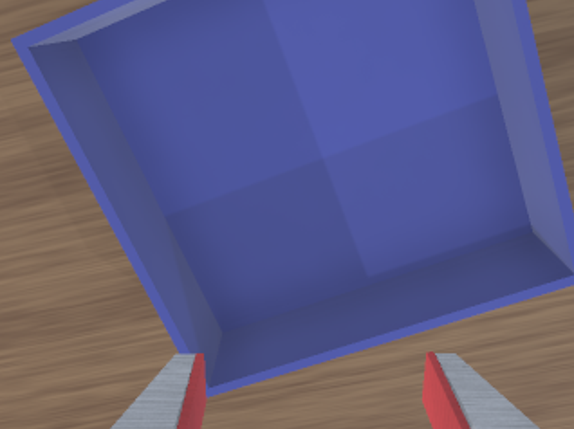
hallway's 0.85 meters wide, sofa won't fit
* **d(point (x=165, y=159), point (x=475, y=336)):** 0.29 meters
